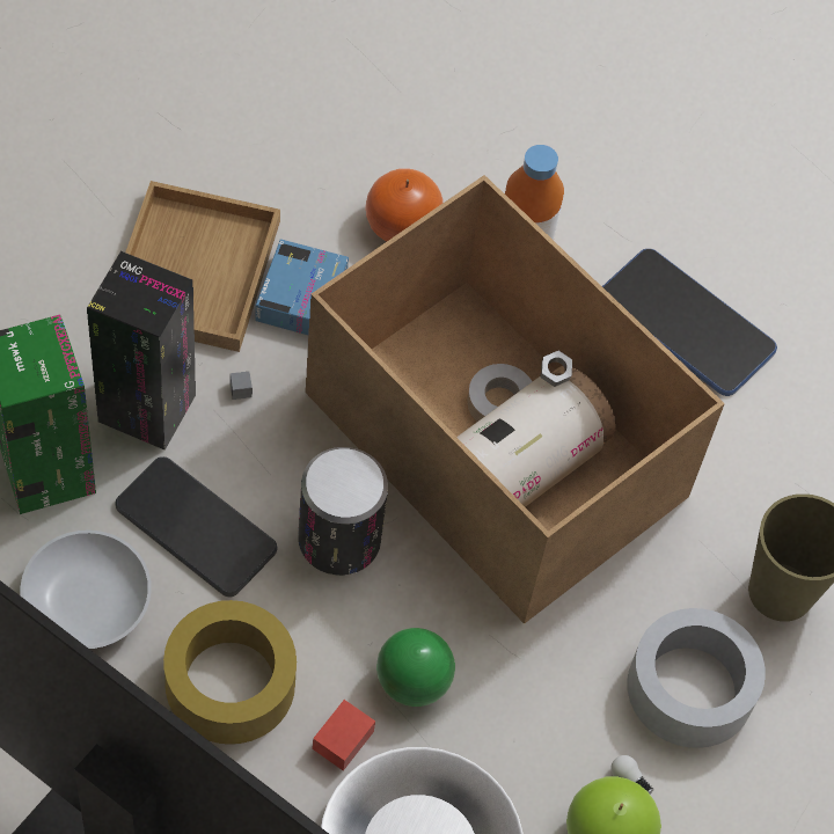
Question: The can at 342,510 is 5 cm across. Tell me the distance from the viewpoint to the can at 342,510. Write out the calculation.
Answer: Physical size = 5.0 cm (given)
Edges: (300, 508), (383, 514)
Size in pixels = sqrt((383 - 300)**2 + (514 - 508)**2) = 83 px
Focal length ~ 2280 px
Distance from the camera = focal length * physical size / size in pixels = 2280 * 5.0 / 83 = 137.3 cm
